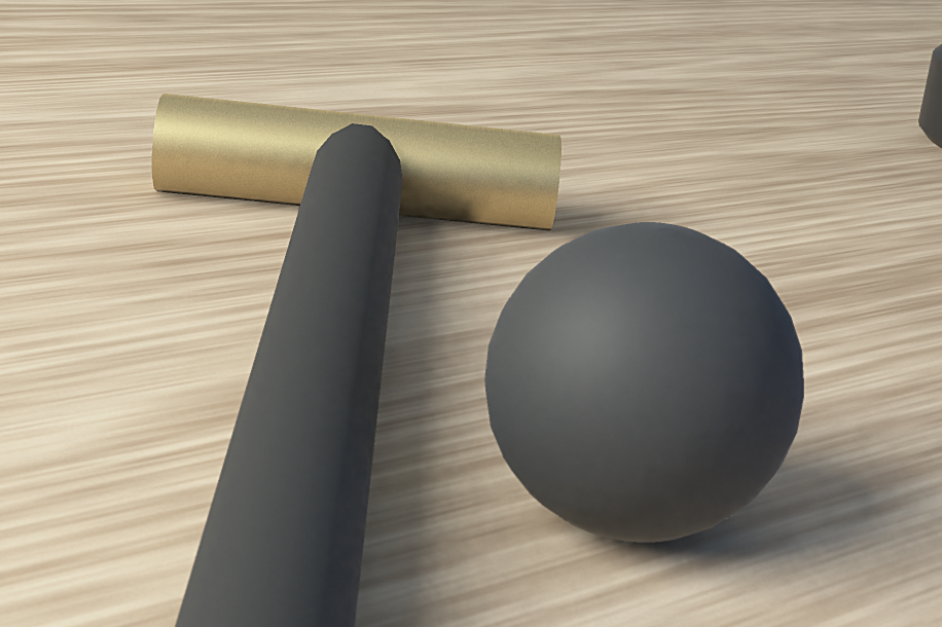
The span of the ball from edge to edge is 5.5 centimetres.
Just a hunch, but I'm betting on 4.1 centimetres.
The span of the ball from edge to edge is 5.5 centimetres.
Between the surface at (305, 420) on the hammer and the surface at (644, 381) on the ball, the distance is 5.6 centimetres.
